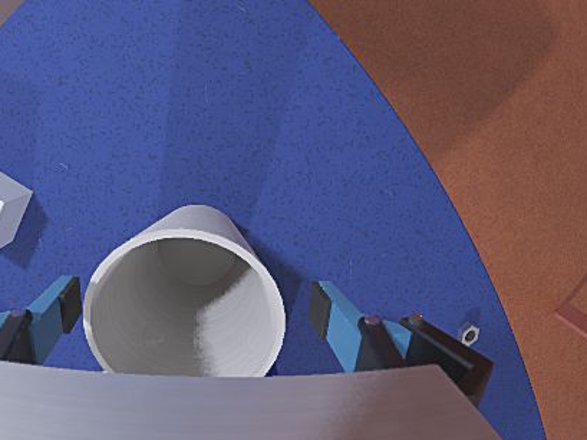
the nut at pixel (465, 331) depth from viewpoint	0.295 metres
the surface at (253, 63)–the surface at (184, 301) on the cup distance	0.151 metres
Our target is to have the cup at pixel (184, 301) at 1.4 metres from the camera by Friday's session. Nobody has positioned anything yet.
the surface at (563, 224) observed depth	1.161 metres
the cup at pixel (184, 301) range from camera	0.23 metres
